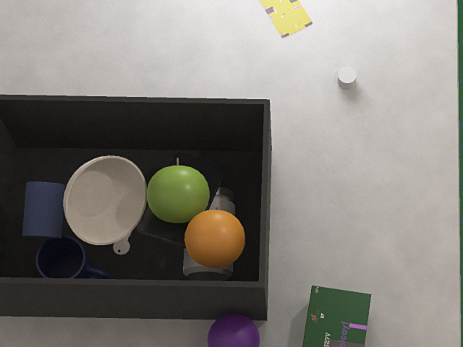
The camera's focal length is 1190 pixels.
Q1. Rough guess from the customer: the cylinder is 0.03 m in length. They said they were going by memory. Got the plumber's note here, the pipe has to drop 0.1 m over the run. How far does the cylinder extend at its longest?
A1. 0.07 m

